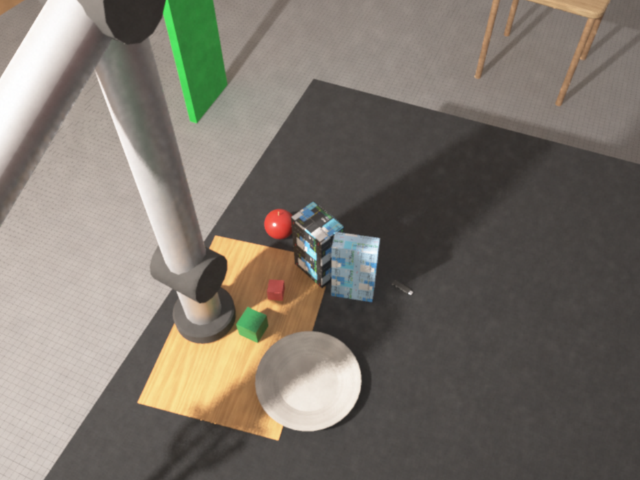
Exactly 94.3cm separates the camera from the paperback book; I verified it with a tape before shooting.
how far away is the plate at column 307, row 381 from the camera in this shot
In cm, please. 114.6
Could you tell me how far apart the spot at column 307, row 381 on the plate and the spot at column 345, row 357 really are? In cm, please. 8.7
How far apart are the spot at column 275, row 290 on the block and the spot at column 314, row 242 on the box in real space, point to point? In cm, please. 15
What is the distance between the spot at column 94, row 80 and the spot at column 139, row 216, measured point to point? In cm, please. 89.8
